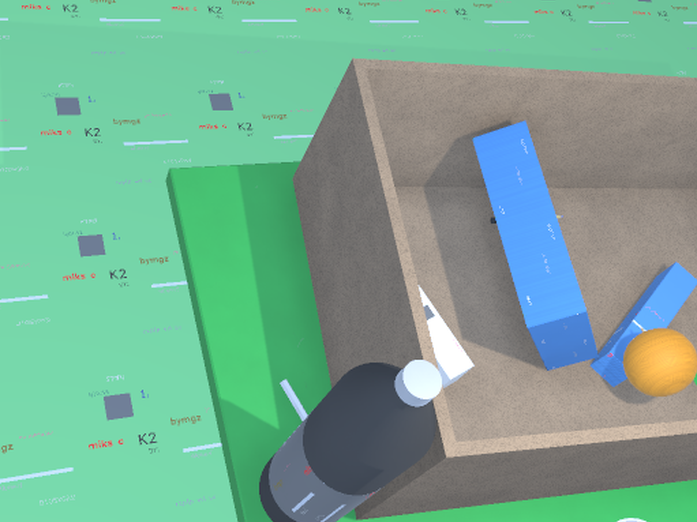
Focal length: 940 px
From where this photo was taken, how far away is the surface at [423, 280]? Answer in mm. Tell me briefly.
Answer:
The depth is 1087 mm.
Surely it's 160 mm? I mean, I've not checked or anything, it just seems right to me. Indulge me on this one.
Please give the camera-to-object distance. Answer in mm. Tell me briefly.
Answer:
Roughly 1087 mm.
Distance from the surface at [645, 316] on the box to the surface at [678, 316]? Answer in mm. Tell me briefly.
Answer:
About 97 mm apart.
